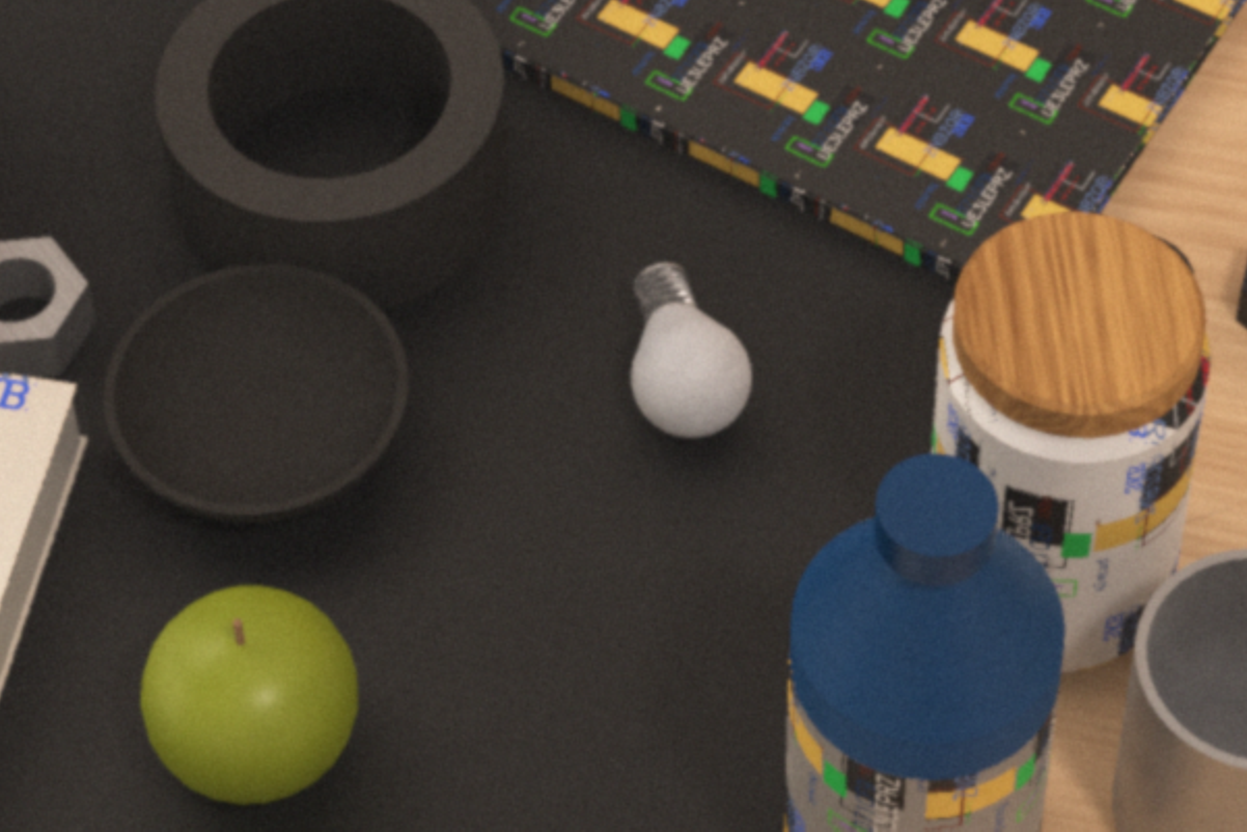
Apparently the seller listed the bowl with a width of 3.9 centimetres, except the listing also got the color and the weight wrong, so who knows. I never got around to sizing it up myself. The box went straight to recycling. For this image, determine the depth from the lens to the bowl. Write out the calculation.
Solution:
Real size ~ 9.0 cm
Opposite edges: (104, 394), (405, 394)
Size in pixels = 405 - 104 = 301 px
Focal length ~ 3920 px
Depth = focal length * real size / size in pixels = 3920 * 9.0 / 301 = 117.2 cm
